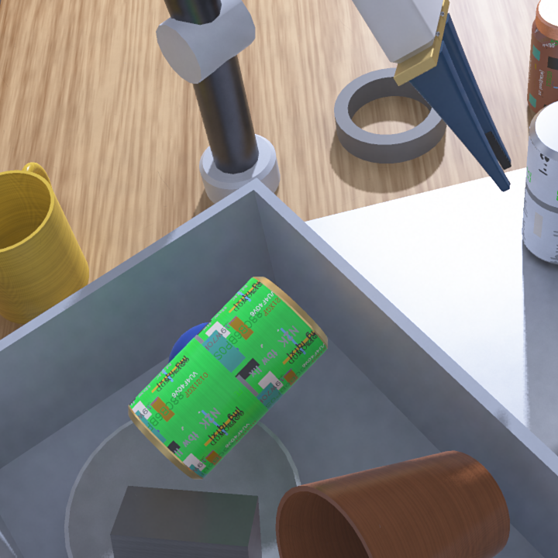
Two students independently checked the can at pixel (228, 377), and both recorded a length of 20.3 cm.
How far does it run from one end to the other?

20.3 cm

